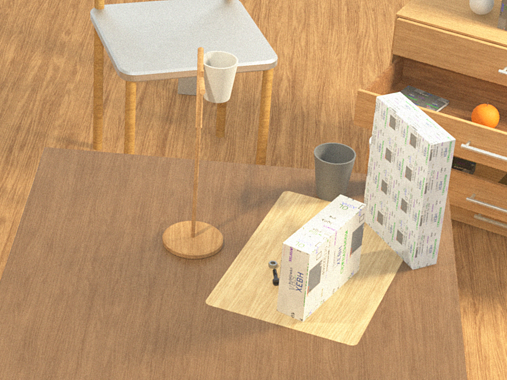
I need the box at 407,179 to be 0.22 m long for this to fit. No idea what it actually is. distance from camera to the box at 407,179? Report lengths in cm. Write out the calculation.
Physical span ≈ 30.5 cm
Edges: (398, 255), (417, 107)
Span in the image = √((417 - 398)² + (255 - 107)²) = 149 px
Focal length ≈ 1550 px
Distance from the camera = focal length · physical span / span in the image = 1550 · 30.5 / 149 = 317.3 cm
